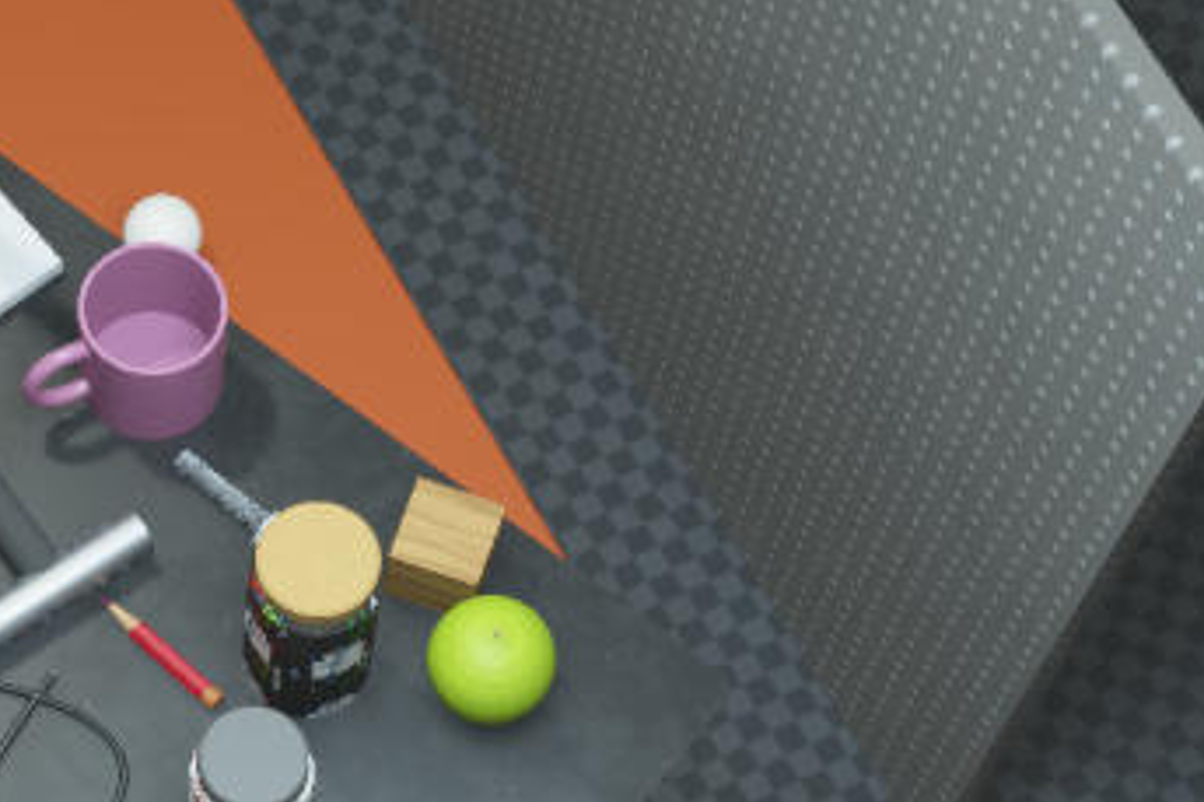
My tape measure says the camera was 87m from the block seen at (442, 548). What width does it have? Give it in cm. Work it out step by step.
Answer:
87m can't be right, so I'll go by the picture.
Distance ≈ 195.6 cm
Opposite edges: (397, 533), (487, 563)
Size in the image = sqrt((487 - 397)^2 + (563 - 533)^2) = 95 px
Focal length ≈ 3760 px
True size = distance * size in the image / focal length = 195.6 * 95 / 3760 = 4.9 cm
